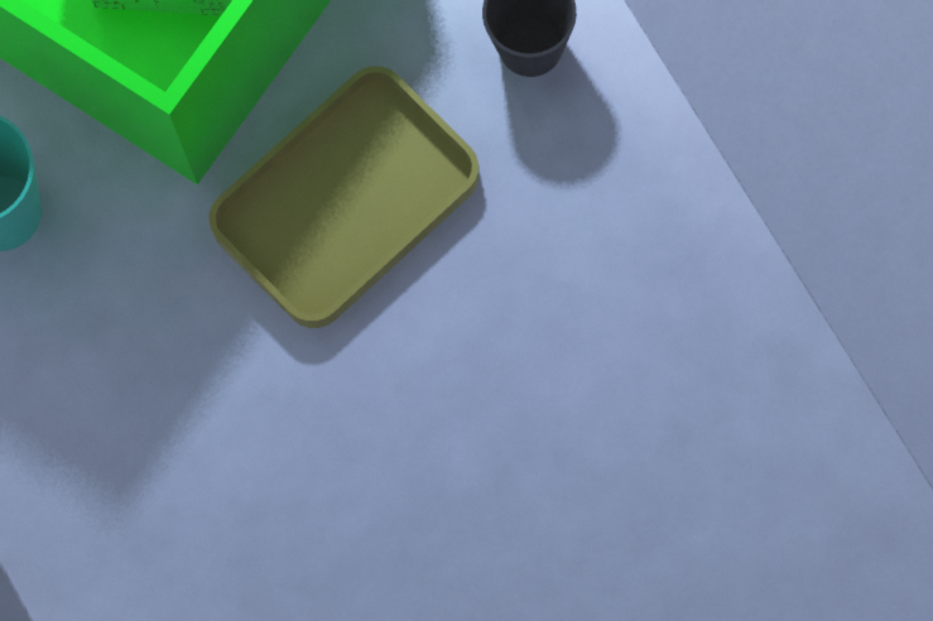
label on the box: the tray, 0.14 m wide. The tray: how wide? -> 0.14 m
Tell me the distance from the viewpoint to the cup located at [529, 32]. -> 2.44 m
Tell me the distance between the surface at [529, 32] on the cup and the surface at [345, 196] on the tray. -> 0.2 m
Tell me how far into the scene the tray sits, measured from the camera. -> 2.4 m
